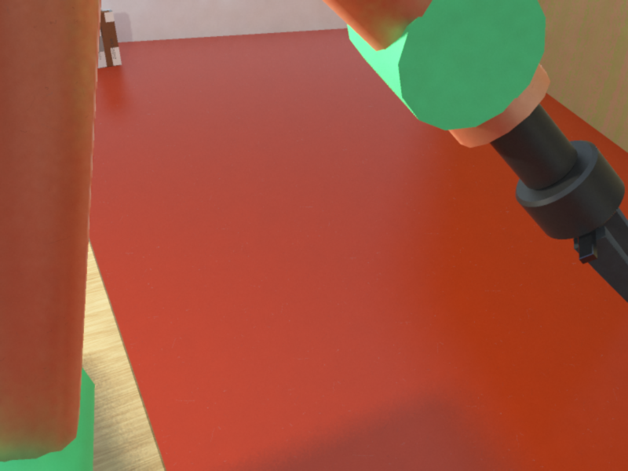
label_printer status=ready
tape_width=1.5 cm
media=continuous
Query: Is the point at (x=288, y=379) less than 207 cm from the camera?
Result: Yes
